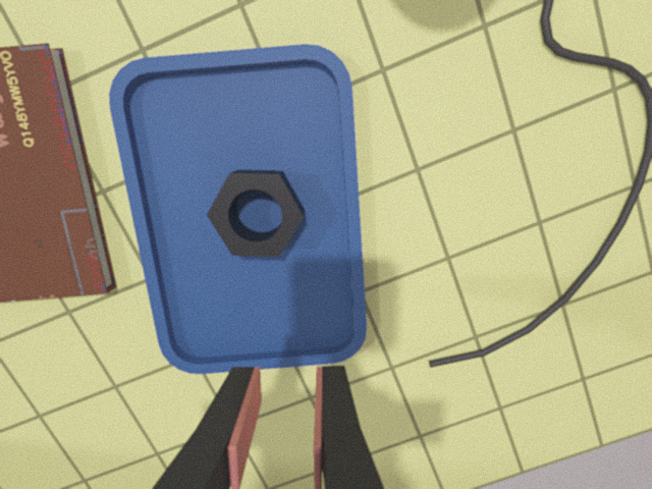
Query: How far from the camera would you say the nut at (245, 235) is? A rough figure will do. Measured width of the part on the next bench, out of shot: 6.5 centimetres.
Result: 20 centimetres
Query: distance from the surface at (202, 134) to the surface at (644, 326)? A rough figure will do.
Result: 26 centimetres
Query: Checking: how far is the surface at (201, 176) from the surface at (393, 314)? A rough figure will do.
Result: 13 centimetres
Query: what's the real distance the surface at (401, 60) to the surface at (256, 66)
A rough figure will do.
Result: 7 centimetres
